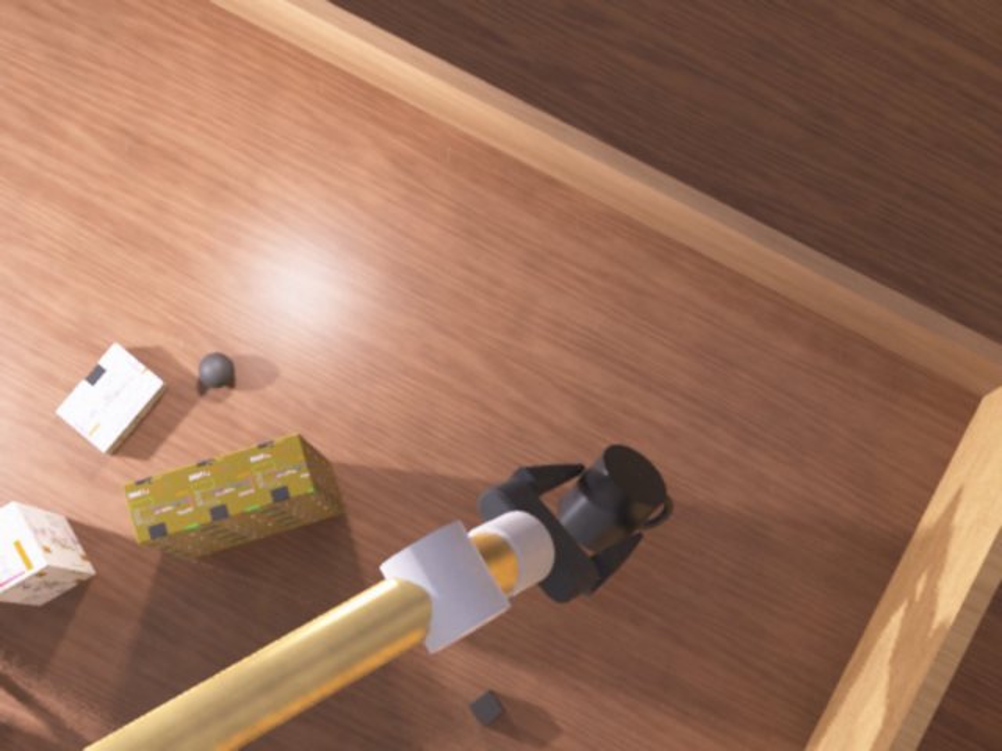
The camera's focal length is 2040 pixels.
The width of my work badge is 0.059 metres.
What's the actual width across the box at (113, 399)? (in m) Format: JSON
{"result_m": 0.1}
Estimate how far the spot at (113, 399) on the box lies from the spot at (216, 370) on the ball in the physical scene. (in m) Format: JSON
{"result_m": 0.1}
